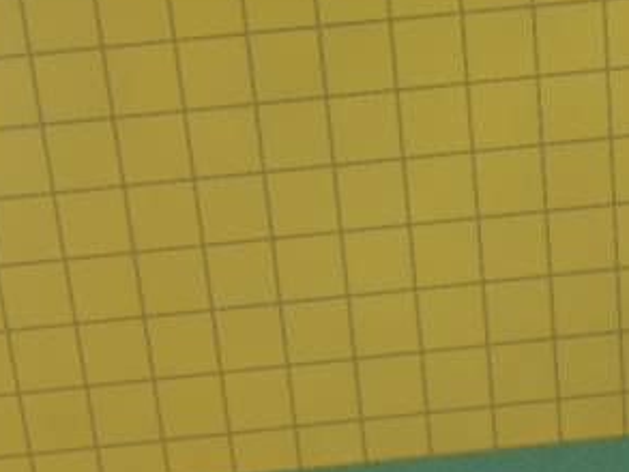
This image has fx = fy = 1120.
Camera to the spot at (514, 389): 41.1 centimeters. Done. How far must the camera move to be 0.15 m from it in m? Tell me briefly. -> That would be 0.261 m.
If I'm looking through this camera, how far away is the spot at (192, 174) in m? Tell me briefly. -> 0.389 m.
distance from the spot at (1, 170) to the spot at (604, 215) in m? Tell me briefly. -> It comes to 0.21 m.
